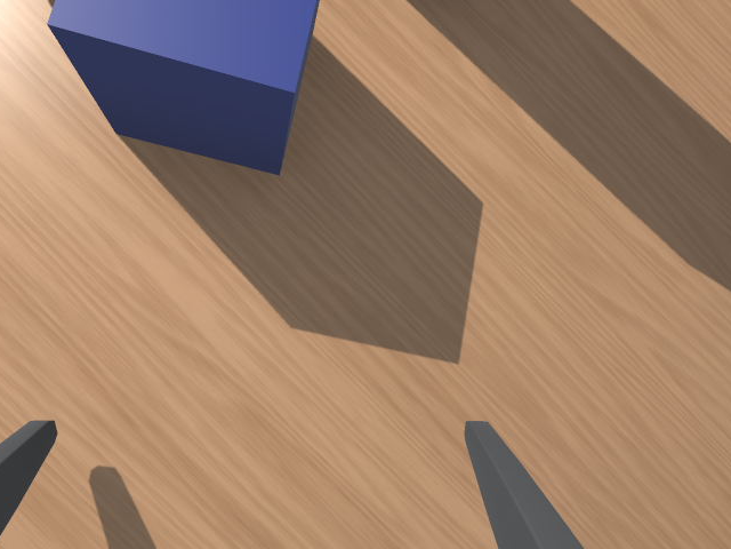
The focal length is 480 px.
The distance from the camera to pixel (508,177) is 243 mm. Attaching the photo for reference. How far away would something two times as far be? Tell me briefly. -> It works out to 486 mm.
